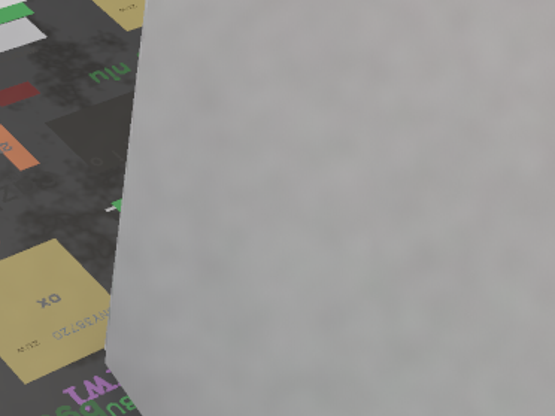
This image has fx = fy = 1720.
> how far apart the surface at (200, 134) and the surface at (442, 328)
approx 0.131 m
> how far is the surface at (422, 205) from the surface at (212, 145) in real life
Around 0.116 m.
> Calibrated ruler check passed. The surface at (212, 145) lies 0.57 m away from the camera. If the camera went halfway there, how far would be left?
That comes to 0.285 m.
